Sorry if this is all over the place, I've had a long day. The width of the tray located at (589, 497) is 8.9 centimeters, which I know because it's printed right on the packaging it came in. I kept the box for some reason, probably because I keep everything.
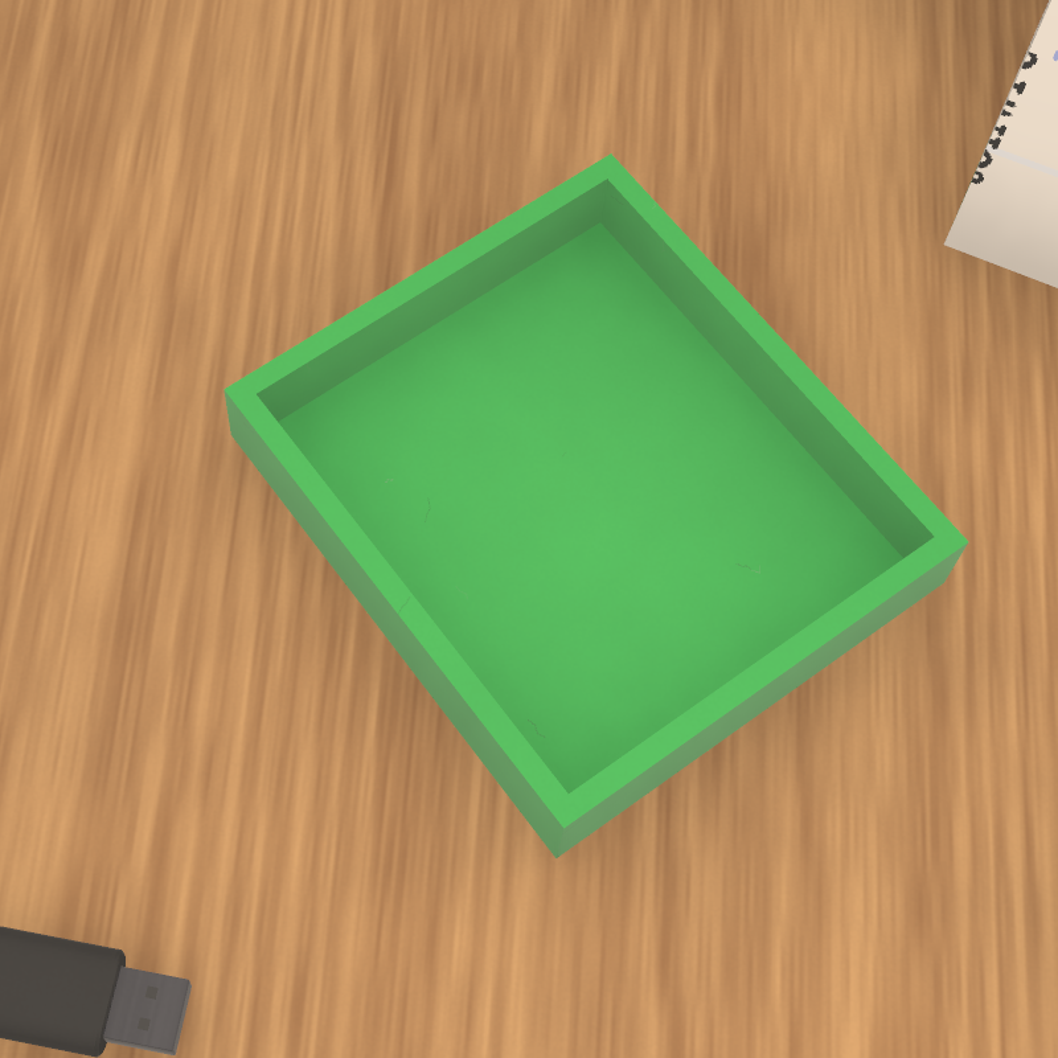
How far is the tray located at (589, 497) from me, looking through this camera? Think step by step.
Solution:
Physical span ~ 8.9 cm, as given
Edges: (387, 636), (778, 336)
Apparent span = sqrt((778 - 387)**2 + (636 - 336)**2) = 493 px
Focal length ~ 2030 px
Depth = focal length * physical span / apparent span = 2030 * 8.9 / 493 = 36.6 cm
